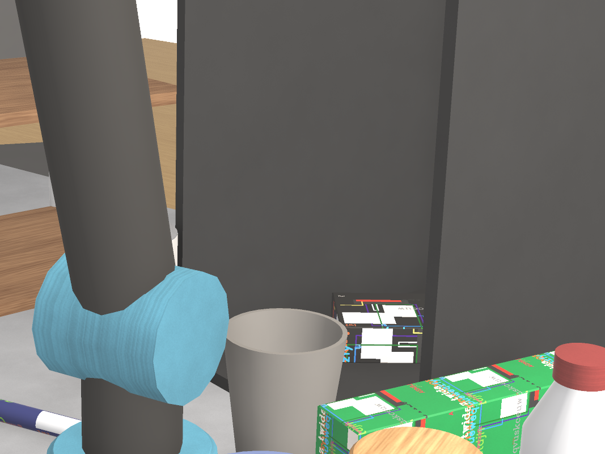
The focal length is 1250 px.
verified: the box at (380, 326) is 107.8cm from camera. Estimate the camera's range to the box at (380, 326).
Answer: 107.8cm
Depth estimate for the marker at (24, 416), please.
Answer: 95.7cm
